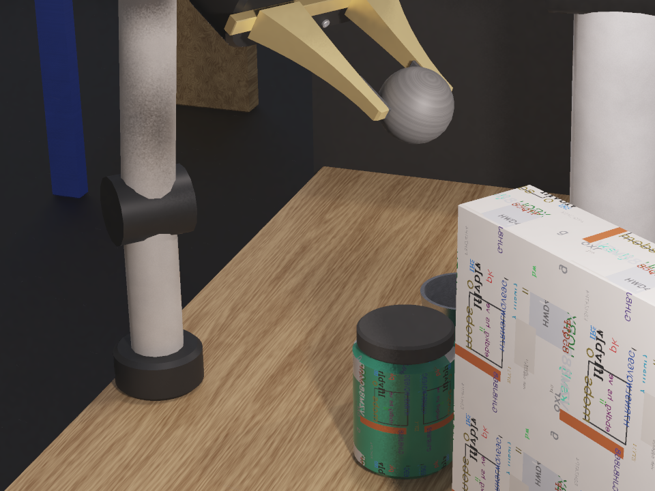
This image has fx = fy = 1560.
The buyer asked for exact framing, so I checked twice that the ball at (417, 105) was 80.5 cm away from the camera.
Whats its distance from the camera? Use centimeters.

80.5 centimeters

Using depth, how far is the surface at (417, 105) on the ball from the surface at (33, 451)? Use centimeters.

roughly 176.6 centimeters

